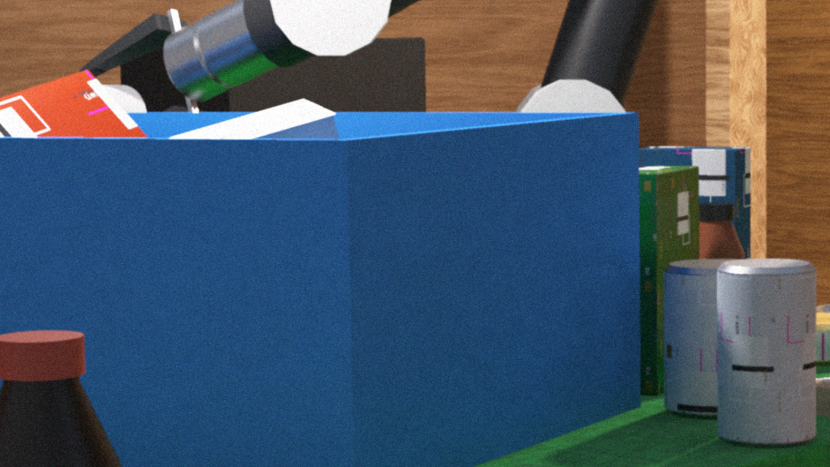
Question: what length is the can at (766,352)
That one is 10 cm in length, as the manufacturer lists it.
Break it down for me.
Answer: Actual size ≈ 10.0 cm (as stated)
So the length is 10.0 cm.
